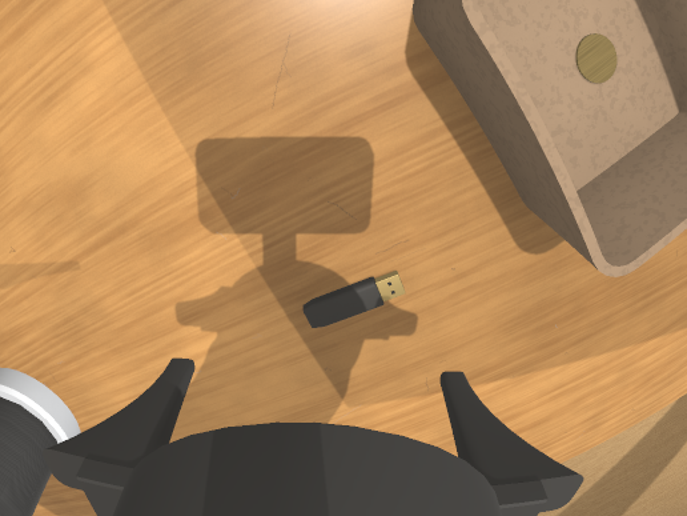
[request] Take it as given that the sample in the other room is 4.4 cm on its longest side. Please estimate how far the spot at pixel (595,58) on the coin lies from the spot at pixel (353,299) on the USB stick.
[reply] Approx. 16.8 cm
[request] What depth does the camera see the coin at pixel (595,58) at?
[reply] Approx. 17.6 cm
